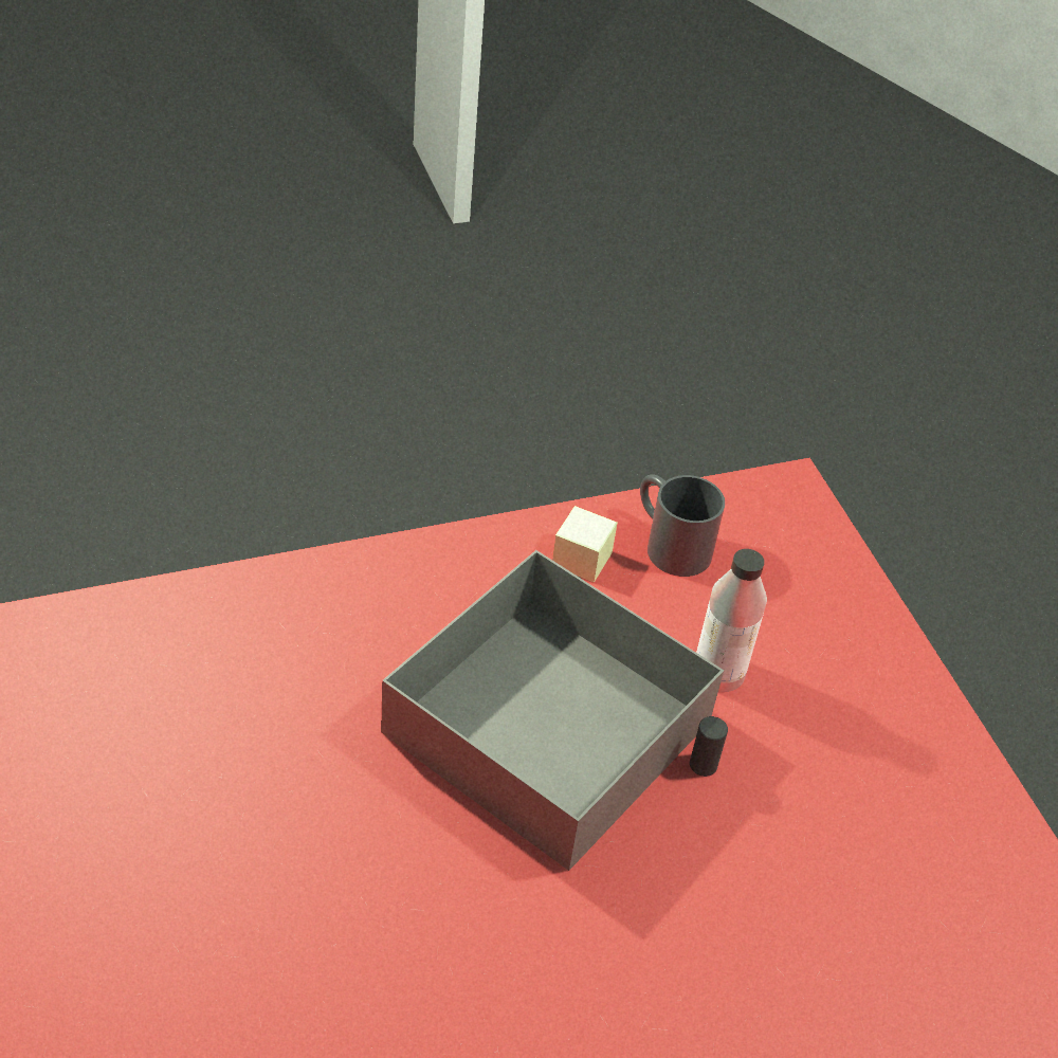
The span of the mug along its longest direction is 0.11 m.
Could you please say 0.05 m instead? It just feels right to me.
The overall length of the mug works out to 0.11 m.
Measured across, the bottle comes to 0.05 m.
